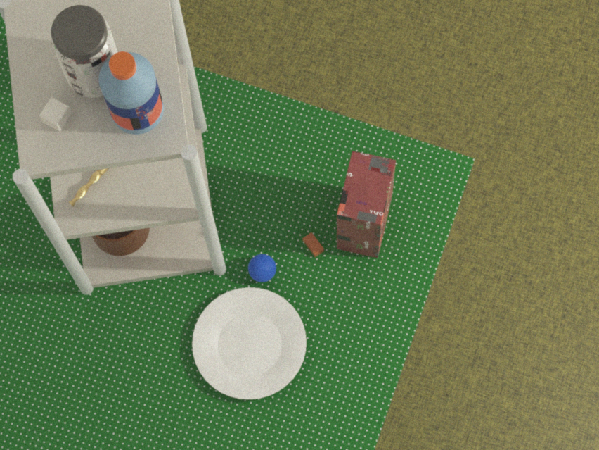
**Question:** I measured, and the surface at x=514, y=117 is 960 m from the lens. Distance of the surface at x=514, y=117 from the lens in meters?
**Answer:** It looks closer to 3.42 m, so I'd double-check that 960 m.

